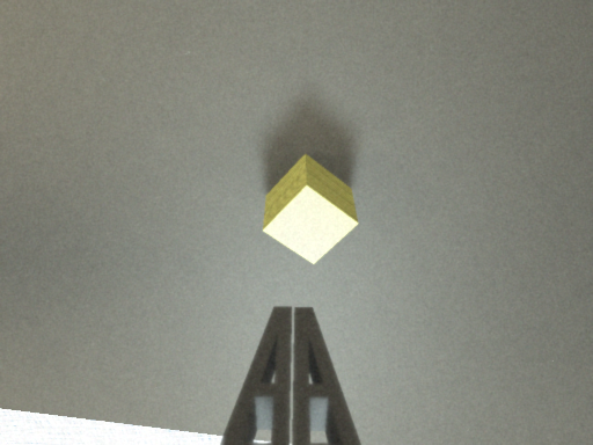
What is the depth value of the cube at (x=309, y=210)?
168 millimeters
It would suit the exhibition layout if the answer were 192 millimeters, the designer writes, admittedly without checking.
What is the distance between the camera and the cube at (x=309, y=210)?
168 millimeters
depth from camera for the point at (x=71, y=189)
190 millimeters
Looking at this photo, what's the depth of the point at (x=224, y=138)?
178 millimeters
